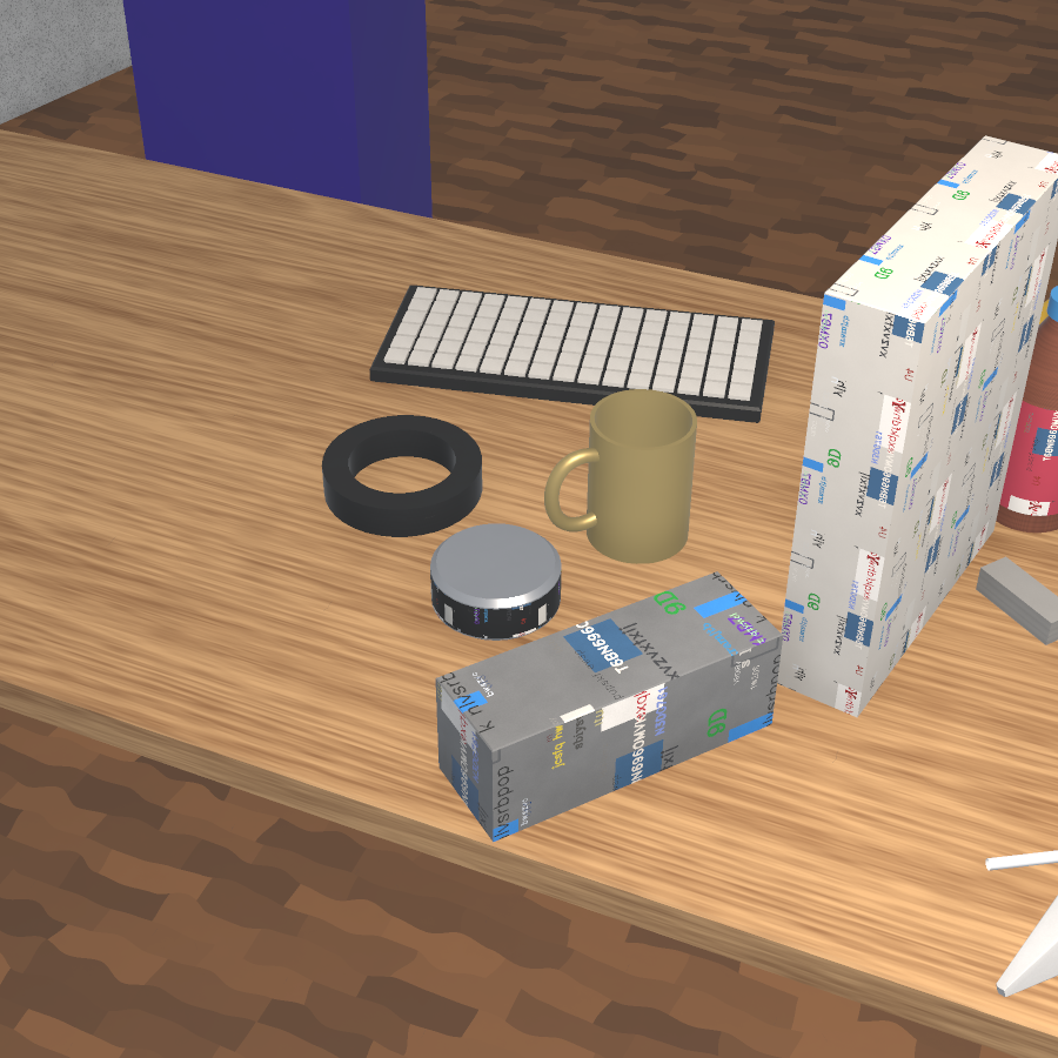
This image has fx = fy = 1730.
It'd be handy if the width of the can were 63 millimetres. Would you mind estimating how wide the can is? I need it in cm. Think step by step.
Distance ≈ 110.5 cm
Endpoints: (430, 581), (560, 581)
Size in pixels = 560 - 430 = 130 px
Actual size = distance × size in pixels / focal length = 110.5 × 130 / 1730 = 8.3 cm
